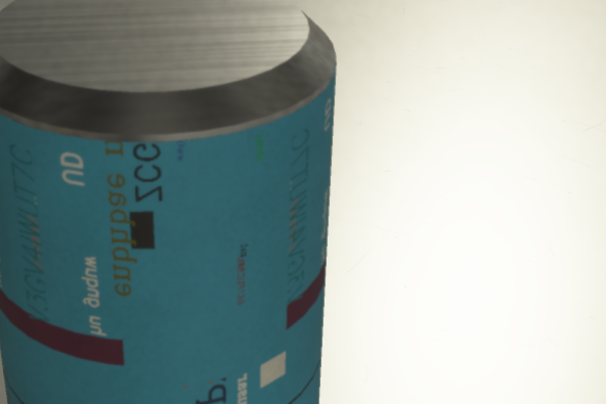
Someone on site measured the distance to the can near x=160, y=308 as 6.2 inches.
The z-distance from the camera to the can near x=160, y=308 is 6.2 inches.
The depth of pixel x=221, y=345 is 6.4 inches.
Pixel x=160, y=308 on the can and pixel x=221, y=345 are 0.5 inches apart.
